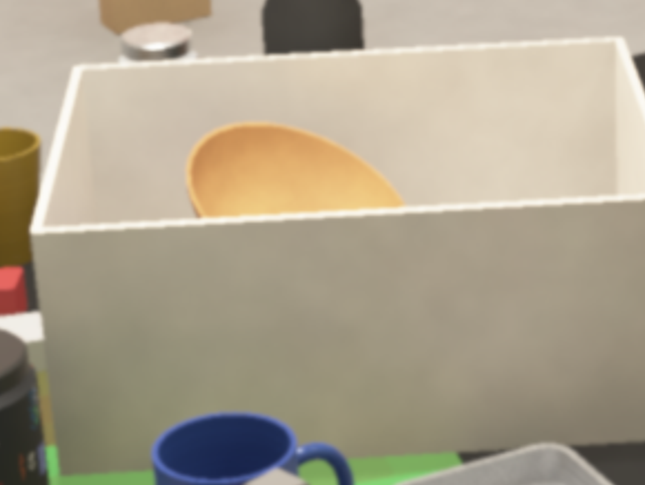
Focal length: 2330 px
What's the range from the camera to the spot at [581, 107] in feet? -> 5.6 ft from the camera.
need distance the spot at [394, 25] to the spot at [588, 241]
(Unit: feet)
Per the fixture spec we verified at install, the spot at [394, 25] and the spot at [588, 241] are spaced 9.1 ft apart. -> It comes to 9.1 ft.
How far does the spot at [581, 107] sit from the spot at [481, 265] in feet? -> I get 0.9 ft.
